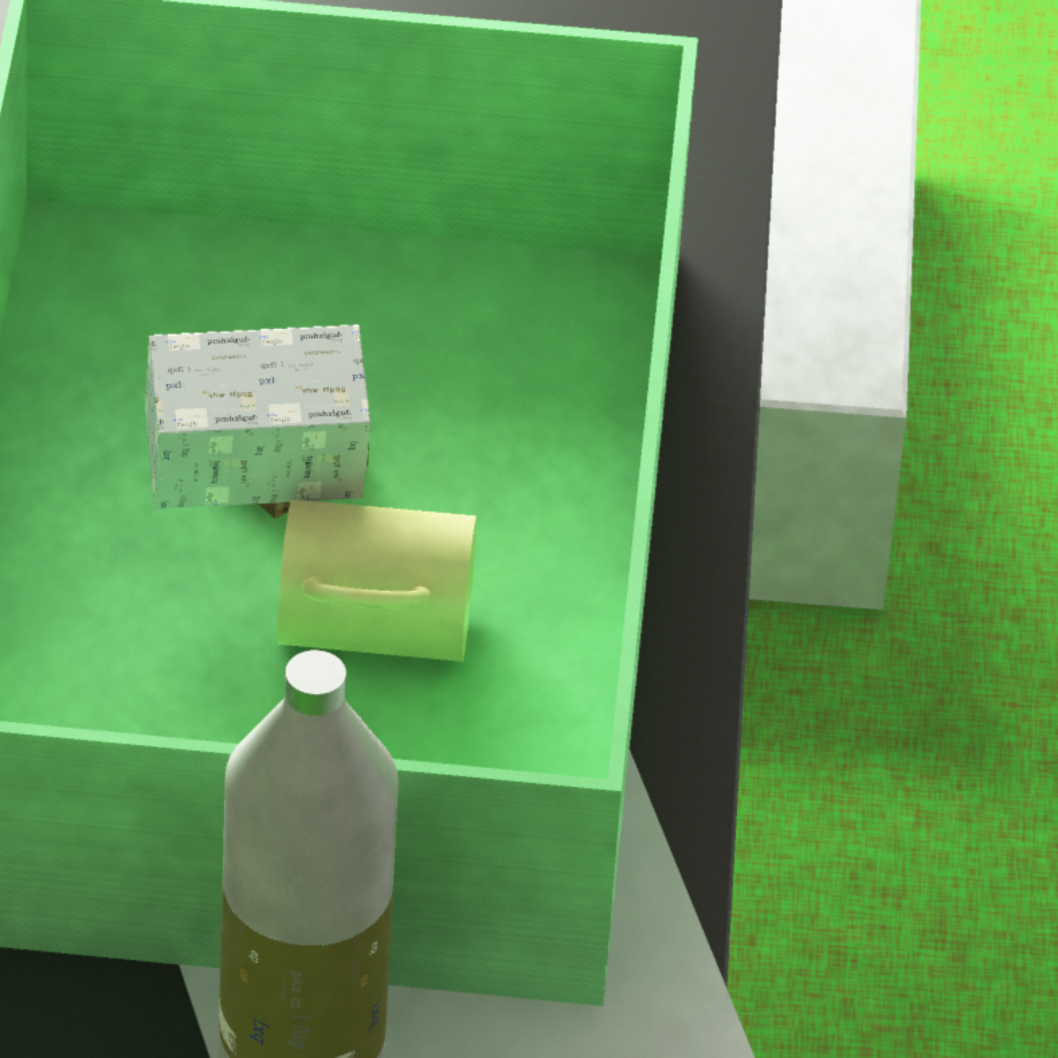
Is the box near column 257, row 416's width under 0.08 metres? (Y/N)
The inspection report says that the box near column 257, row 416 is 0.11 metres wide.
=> N
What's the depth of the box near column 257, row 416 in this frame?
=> The depth is 3.4 metres.
